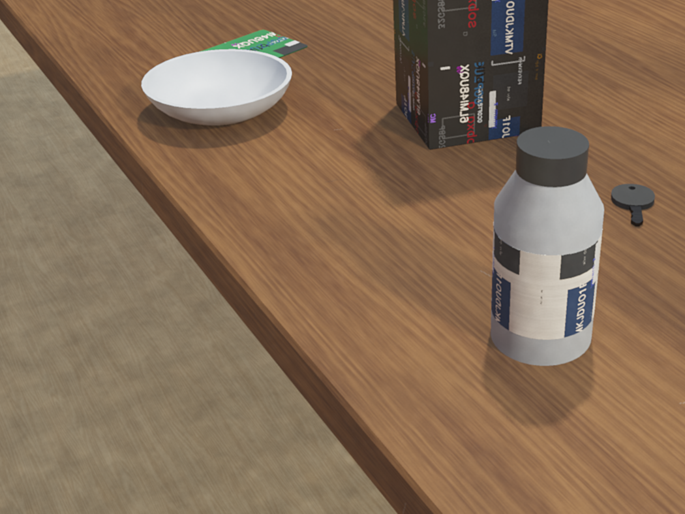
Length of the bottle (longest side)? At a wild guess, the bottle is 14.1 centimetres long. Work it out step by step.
Distance ≈ 43.4 cm
Opposite edges: (535, 364), (556, 127)
Apparent span = sqrt((556 - 535)^2 + (364 - 127)^2) = 238 px
Focal length ≈ 1000 px
Real span = distance * apparent span / focal length = 43.4 * 238 / 1000 = 10.3 cm
